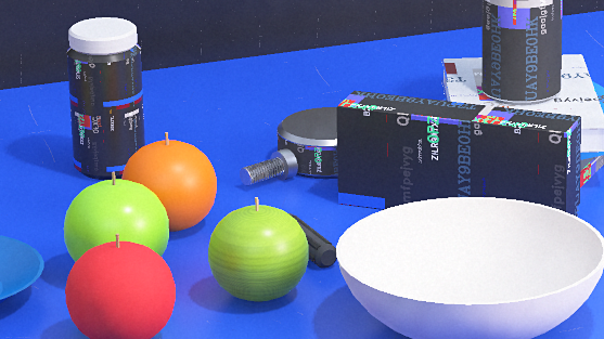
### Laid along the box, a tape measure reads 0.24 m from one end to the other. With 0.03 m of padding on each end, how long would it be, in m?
0.3

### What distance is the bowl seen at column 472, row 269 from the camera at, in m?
2.59

